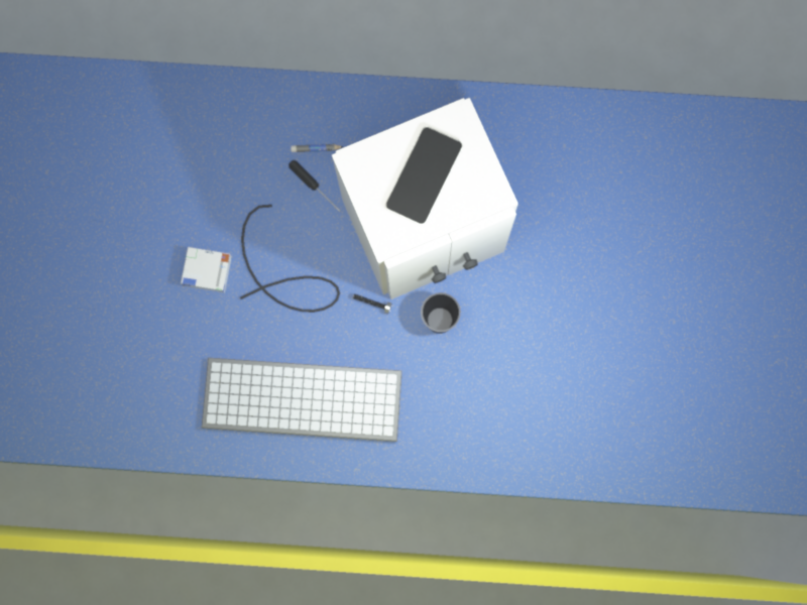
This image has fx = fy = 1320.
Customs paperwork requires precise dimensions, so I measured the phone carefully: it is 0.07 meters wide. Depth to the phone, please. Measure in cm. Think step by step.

True size = 7.0 cm (as stated)
Endpoints: (404, 166), (444, 186)
Size in the image = sqrt((444 - 404)**2 + (186 - 166)**2) = 45 px
Depth = focal length * true size / size in the image = 1320 * 7.0 / 45 = 205.3 cm
